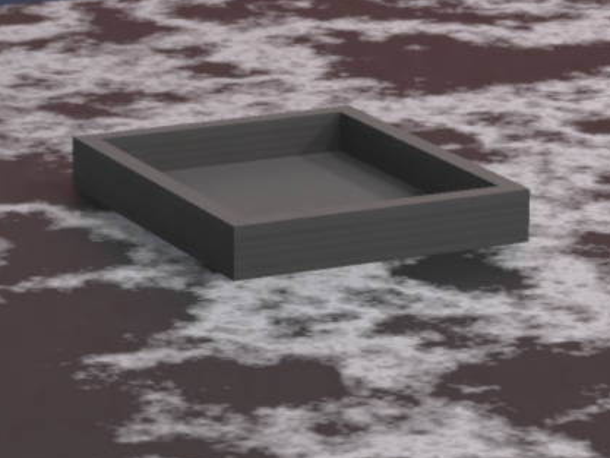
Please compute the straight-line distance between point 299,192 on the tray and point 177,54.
183 mm
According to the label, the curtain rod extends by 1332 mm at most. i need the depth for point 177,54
1157 mm
